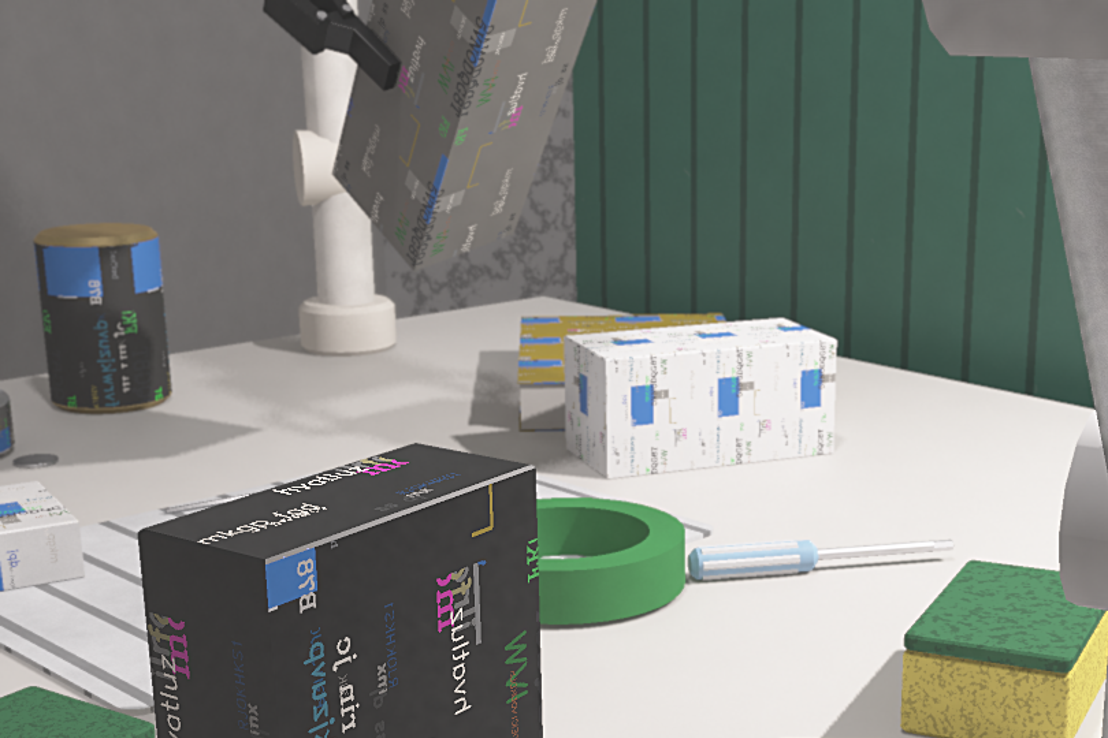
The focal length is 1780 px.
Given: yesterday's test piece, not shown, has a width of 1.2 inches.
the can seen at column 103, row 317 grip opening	2.9 inches.
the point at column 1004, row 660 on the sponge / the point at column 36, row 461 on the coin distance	24.1 inches.
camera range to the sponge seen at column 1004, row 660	24.7 inches.
